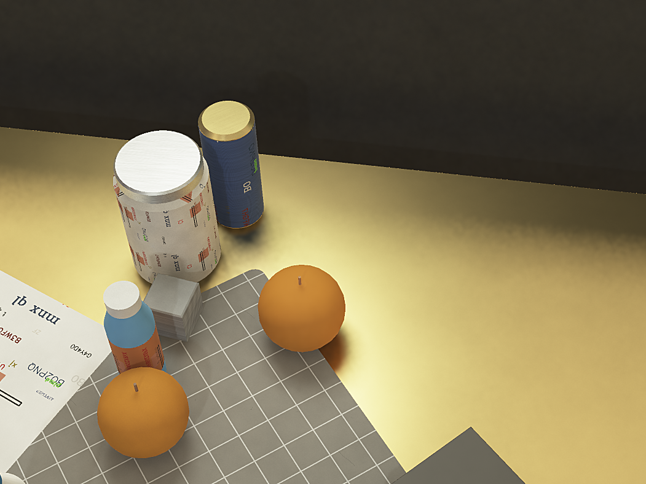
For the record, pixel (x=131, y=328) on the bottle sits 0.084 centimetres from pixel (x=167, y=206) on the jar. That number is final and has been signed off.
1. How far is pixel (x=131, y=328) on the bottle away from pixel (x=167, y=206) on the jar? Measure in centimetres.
Roughly 11.7 centimetres. The 0.084 centimetres figure must have the wrong number or unit.
